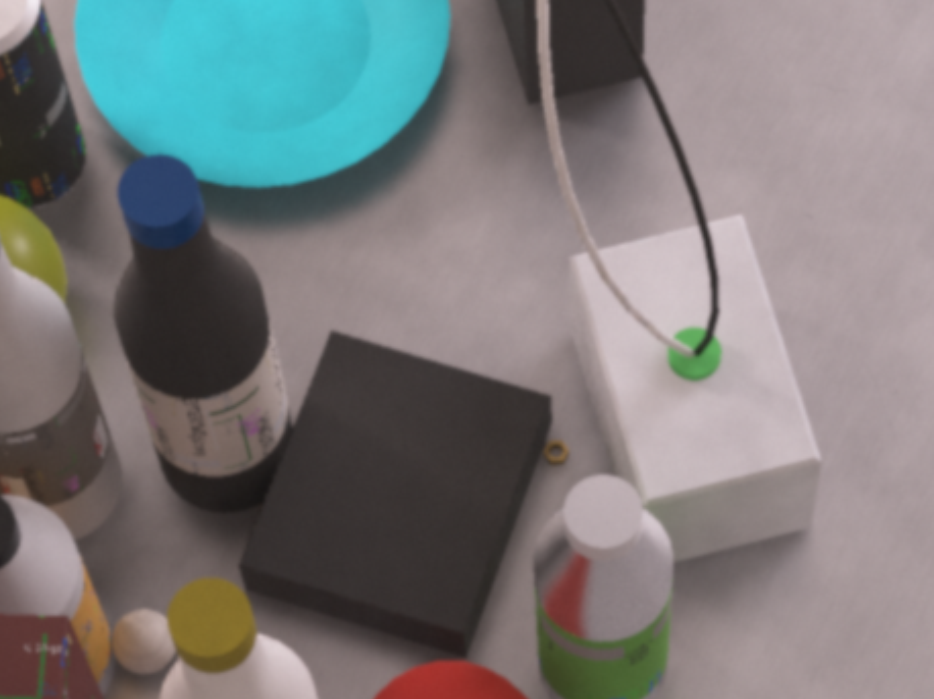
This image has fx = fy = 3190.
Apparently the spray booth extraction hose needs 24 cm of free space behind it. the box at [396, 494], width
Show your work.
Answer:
Depth ≈ 135.5 cm
Edge pixels: (284, 451), (510, 533)
Apparent size = √((510 − 284)² + (533 − 451)²) = 240 px
Real size = depth × apparent size / focal length = 135.5 × 240 / 3190 = 10.2 cm
